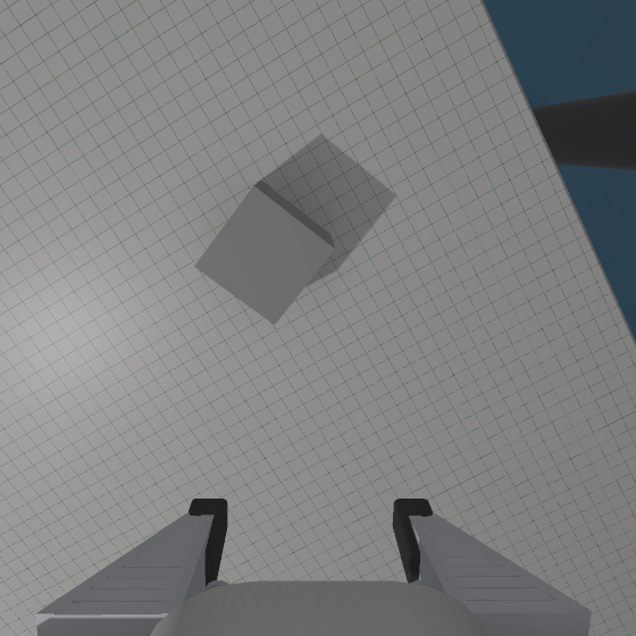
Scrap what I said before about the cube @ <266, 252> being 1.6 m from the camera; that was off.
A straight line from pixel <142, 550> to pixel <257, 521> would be 0.29 m long.
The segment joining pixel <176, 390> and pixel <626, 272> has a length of 1.05 m.
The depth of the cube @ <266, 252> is 0.31 m.
